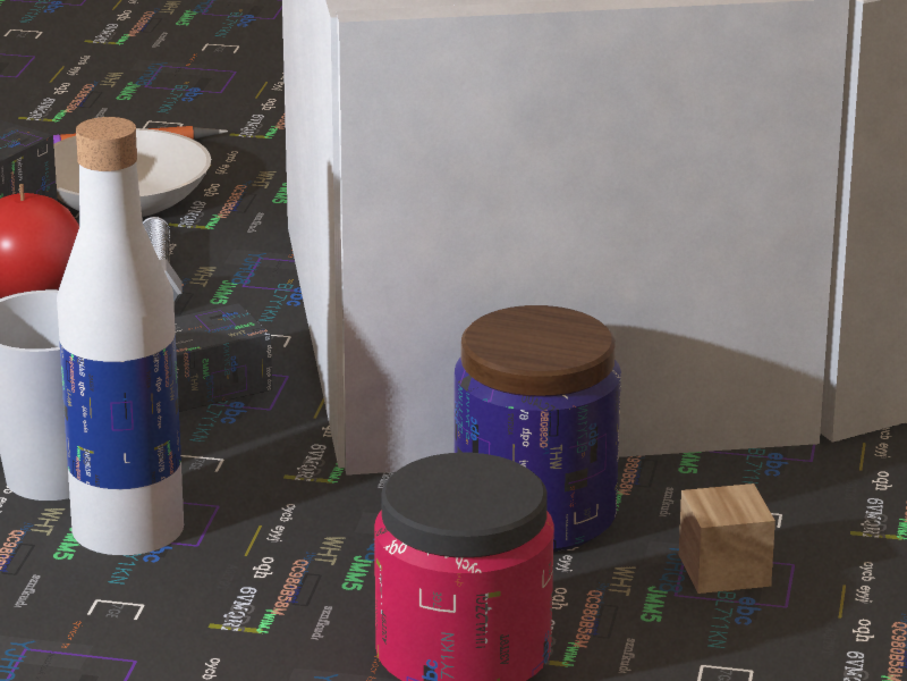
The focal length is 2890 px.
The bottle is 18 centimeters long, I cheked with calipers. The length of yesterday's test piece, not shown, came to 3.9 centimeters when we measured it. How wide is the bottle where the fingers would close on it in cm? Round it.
5 centimeters wide.
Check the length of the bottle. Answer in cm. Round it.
It's 18 centimeters long.
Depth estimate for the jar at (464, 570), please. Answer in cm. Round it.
It's 104 centimeters away.
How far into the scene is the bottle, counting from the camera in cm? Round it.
That's 112 centimeters.
